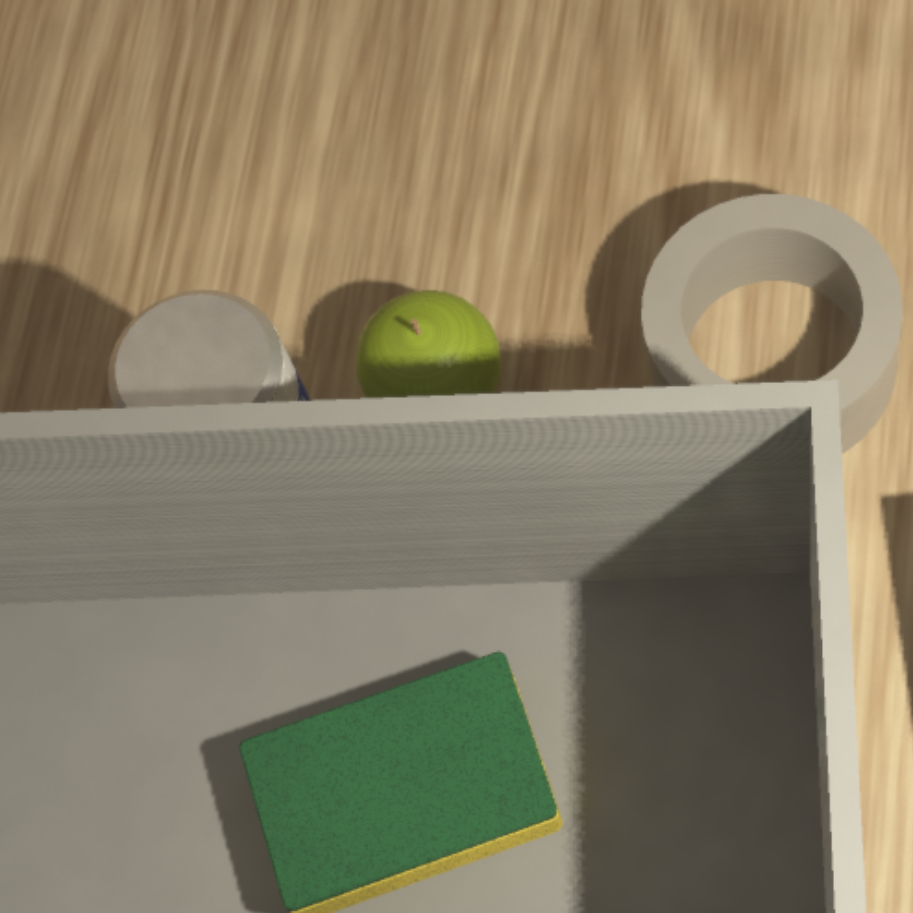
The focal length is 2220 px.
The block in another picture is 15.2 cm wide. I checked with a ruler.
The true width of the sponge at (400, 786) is 7.5 cm.
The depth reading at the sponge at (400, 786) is 86.4 cm.
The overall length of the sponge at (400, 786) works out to 11 cm.
